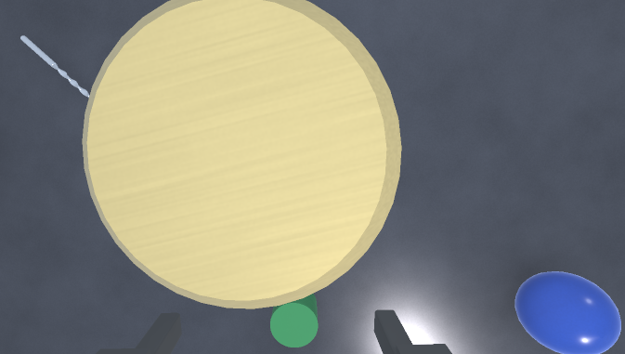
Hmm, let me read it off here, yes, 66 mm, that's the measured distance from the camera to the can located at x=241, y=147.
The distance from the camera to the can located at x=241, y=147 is 66 mm.
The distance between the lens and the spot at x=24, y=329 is 215 mm.
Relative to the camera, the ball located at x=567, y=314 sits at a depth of 175 mm.
